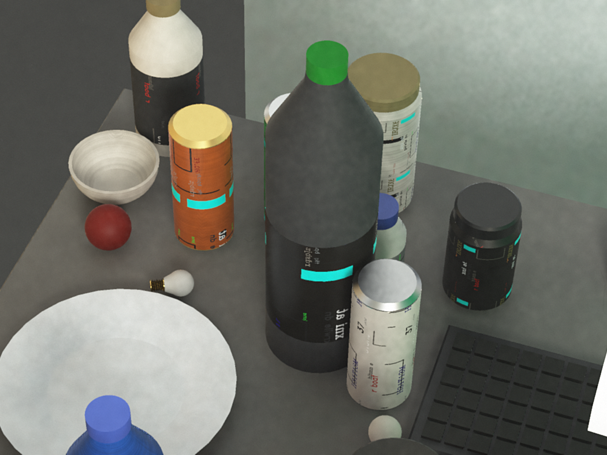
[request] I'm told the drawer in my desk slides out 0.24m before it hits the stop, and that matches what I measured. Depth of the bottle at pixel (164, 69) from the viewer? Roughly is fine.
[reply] 1.5m
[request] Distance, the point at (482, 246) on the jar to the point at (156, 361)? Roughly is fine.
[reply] 0.3m
